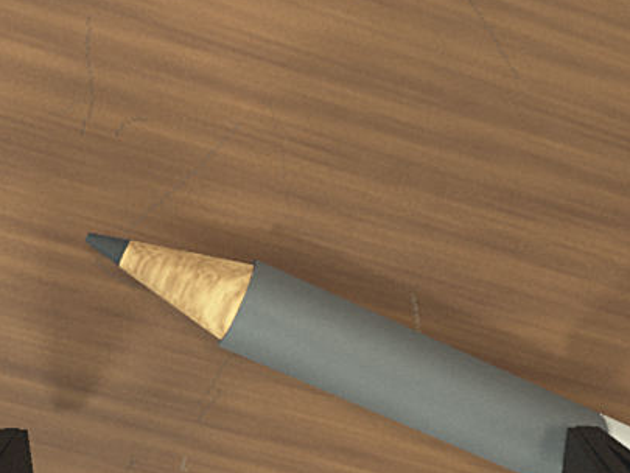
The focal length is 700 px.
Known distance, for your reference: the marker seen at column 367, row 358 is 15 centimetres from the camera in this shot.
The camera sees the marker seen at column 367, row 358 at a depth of 15 centimetres.
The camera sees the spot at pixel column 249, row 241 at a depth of 16 centimetres.
